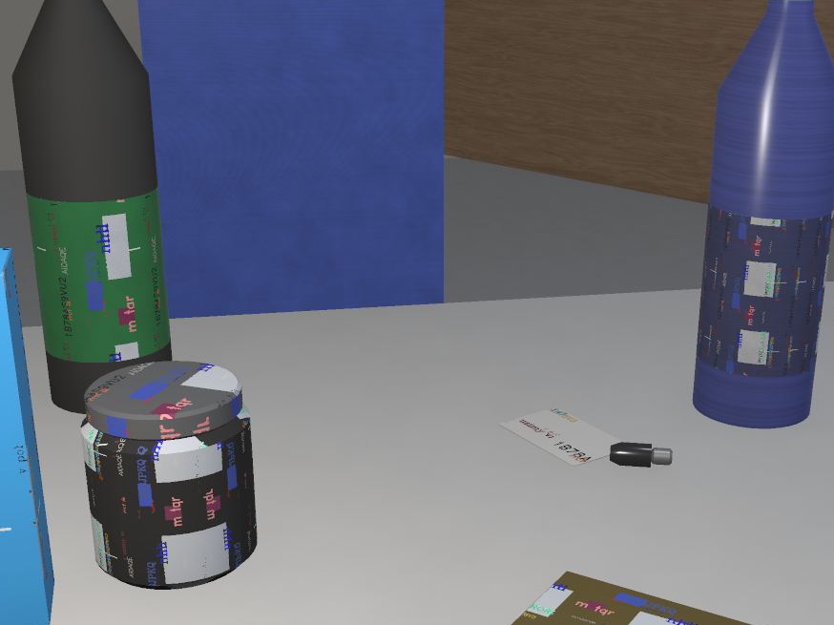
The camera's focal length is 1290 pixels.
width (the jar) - 3in.
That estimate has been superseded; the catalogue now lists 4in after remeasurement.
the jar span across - 4in.
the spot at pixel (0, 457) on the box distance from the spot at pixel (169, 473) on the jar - 4in.
